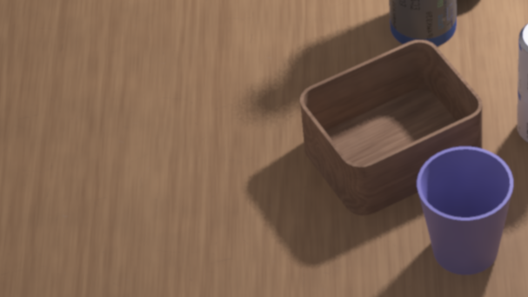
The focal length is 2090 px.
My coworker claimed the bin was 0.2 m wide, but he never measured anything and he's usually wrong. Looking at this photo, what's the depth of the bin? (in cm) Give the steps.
True size: about 16.9 cm
Edges: (313, 163), (471, 88)
Size in pixels = sqrt((471 - 313)^2 + (163 - 88)^2) = 175 px
Distance from the camera = focal length * true size / size in pixels = 2090 * 16.9 / 175 = 201.8 cm
